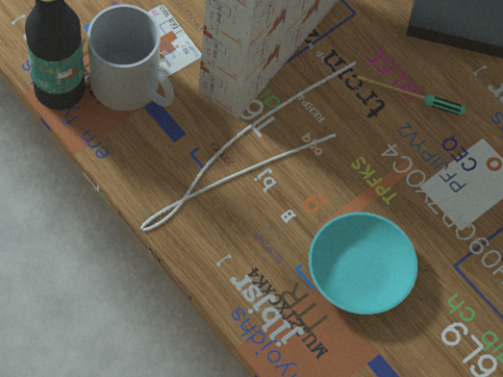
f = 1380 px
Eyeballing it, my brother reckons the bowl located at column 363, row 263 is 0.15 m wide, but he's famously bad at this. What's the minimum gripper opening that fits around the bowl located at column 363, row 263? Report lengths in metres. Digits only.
0.12

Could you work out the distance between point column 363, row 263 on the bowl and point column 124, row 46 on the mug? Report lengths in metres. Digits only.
0.37

